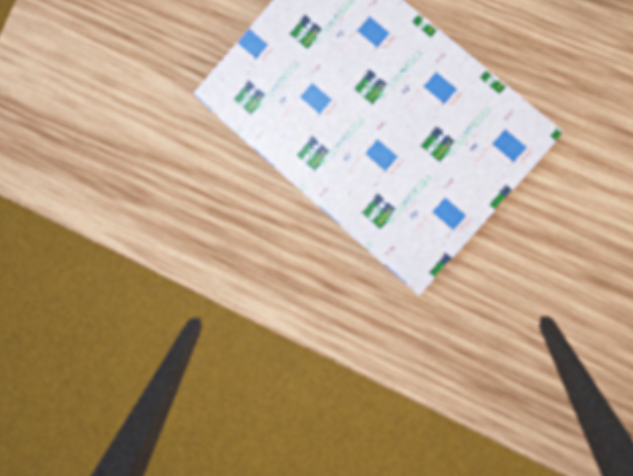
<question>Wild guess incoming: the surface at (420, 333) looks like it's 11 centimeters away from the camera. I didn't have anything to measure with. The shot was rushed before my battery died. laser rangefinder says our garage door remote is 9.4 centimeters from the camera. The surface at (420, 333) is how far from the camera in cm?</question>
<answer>Approximately 33 centimeters.</answer>
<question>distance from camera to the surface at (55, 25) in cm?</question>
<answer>Approximately 36.5 centimeters.</answer>
